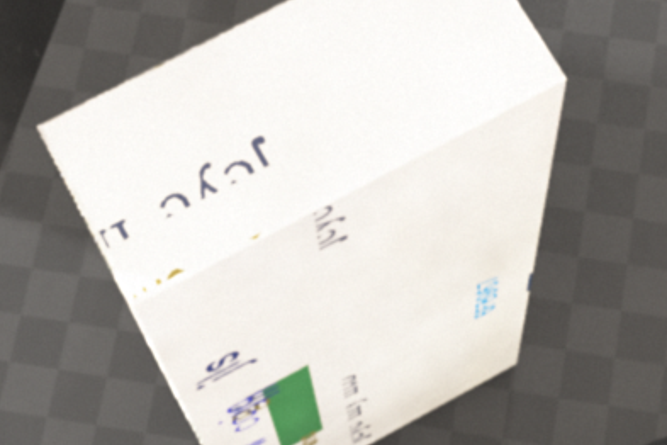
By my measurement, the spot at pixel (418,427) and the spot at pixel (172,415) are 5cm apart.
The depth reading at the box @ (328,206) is 24cm.
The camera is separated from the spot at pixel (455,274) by 29.7cm.
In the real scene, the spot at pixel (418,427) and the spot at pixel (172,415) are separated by 5cm, point to point.
